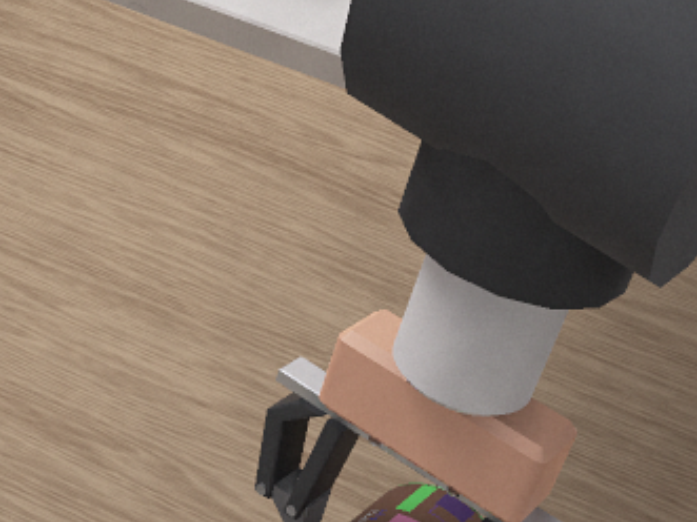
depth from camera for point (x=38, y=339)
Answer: about 1588 millimetres
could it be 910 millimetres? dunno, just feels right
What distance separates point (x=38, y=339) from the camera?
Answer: about 1588 millimetres
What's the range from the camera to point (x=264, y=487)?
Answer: about 551 millimetres
